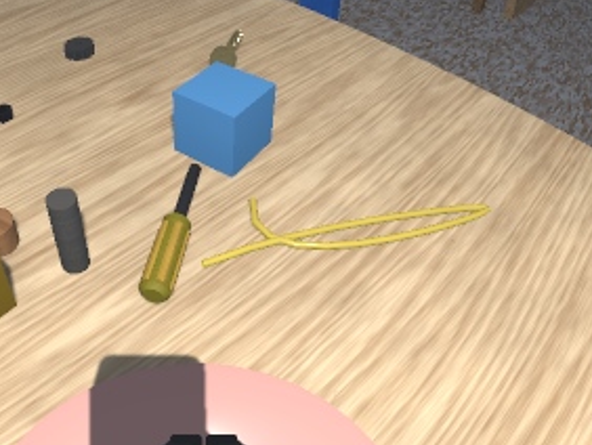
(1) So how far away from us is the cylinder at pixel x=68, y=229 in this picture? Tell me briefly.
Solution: Roughly 310mm from the viewpoint.
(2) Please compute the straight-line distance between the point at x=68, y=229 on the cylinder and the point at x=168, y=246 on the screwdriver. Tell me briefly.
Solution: Just about 60mm.
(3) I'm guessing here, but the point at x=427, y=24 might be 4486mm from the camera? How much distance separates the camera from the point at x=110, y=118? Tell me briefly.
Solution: Close to 450mm.
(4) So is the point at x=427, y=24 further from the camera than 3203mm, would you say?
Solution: No
